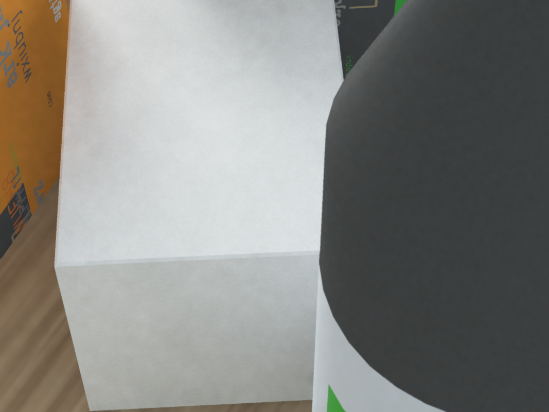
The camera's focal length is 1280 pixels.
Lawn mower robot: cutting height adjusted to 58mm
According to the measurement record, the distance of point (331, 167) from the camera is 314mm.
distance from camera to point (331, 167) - 314mm
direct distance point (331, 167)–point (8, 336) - 309mm
